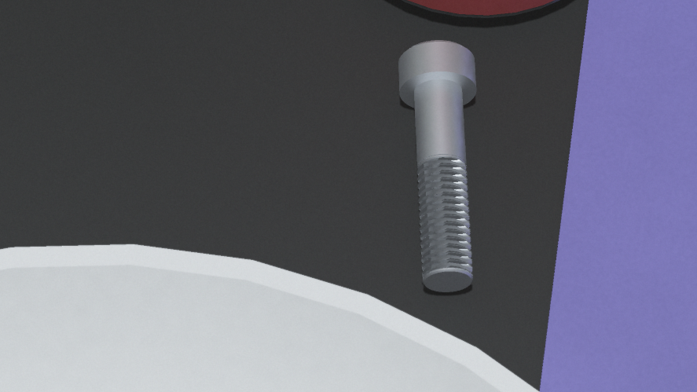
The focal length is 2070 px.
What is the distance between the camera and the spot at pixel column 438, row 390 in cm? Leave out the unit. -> 26.8
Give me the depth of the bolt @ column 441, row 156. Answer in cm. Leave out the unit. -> 32.2
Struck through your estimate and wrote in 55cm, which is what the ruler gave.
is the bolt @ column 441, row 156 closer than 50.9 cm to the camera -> No
